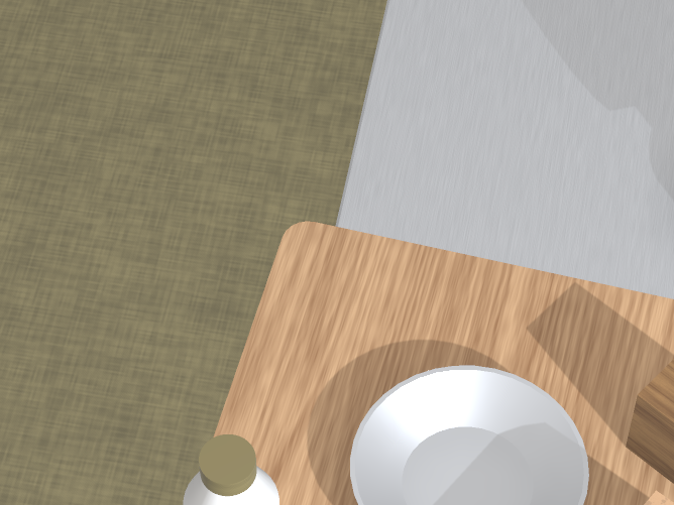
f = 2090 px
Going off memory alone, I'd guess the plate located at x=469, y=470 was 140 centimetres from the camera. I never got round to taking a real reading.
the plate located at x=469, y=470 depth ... 126 centimetres.
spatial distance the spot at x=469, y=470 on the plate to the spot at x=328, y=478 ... 9 centimetres.
